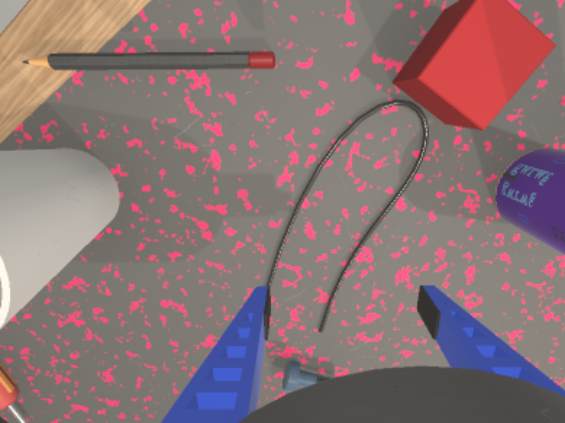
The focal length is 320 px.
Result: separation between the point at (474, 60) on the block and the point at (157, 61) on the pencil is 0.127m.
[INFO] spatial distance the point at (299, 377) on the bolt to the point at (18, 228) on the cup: 0.16m.
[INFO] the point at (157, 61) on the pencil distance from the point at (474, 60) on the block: 0.127m.
